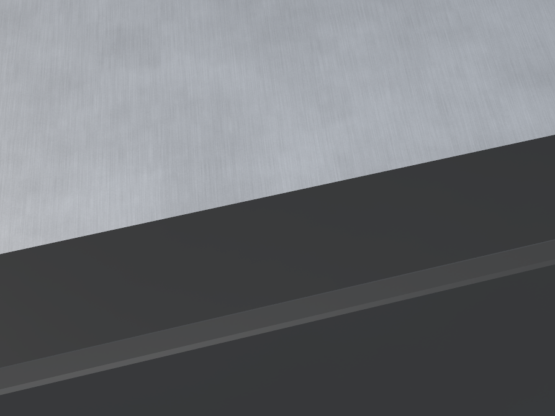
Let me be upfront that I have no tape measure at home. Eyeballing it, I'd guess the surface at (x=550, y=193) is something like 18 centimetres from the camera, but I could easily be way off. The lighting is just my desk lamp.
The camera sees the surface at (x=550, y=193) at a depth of 64 centimetres.
